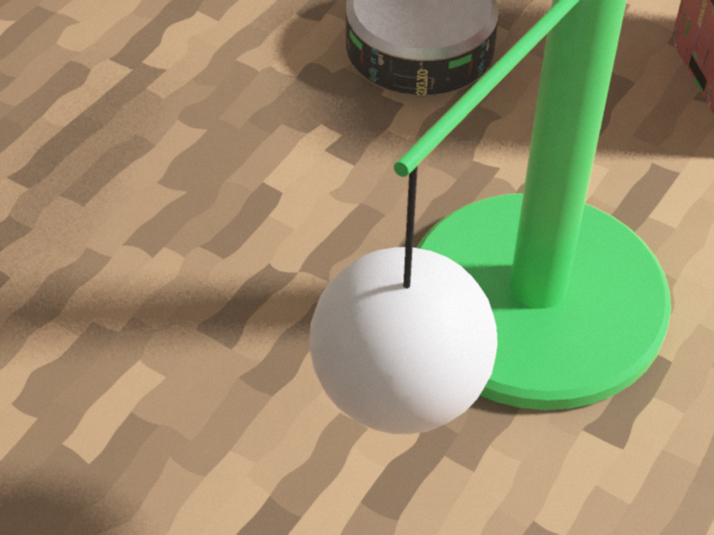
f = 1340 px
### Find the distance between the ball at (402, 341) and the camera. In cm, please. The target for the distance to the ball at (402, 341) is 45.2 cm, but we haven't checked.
44.5 cm

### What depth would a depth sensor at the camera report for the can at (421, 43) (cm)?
72 cm

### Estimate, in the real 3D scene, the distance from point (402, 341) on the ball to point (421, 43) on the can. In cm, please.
31.2 cm

